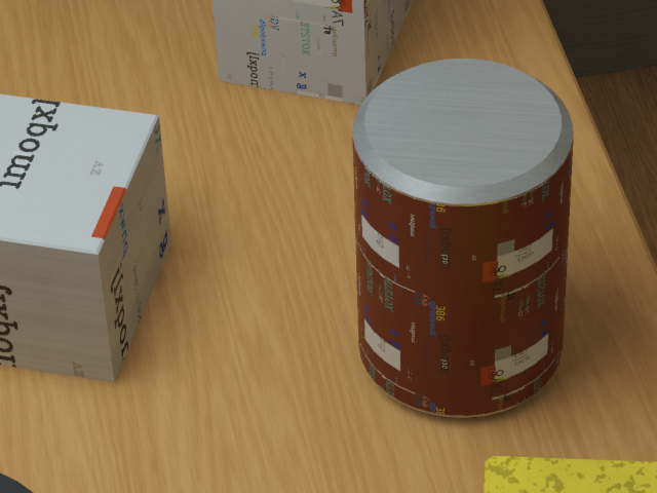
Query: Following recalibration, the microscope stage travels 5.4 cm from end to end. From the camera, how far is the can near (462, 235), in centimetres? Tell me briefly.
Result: About 82.8 cm from the camera.
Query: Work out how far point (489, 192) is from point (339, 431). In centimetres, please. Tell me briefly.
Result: About 12 cm apart.
